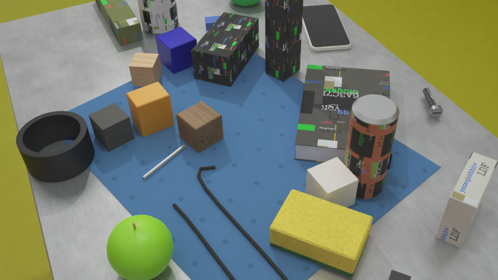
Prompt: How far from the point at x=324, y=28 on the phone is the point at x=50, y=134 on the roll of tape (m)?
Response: approx. 0.508 m

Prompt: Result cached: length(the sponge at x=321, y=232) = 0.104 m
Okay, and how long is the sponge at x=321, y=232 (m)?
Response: 0.104 m

